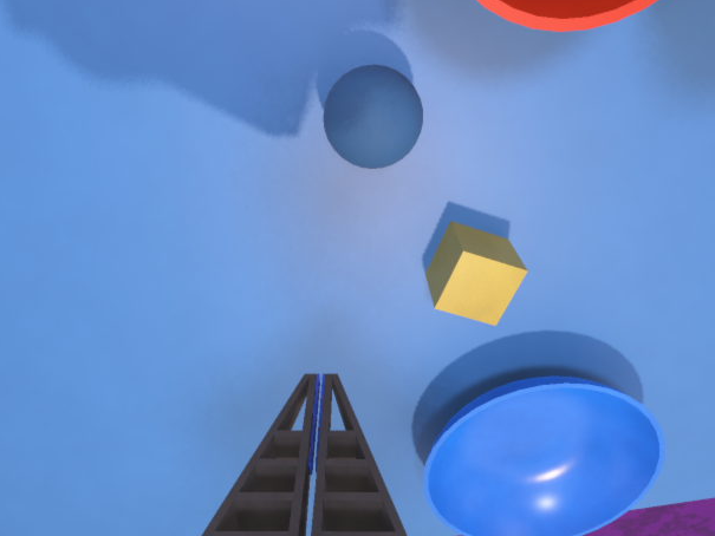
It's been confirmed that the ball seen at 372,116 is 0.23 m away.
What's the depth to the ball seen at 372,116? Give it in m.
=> 0.23 m
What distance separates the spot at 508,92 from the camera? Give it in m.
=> 0.272 m
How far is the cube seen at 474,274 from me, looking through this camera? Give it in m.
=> 0.281 m
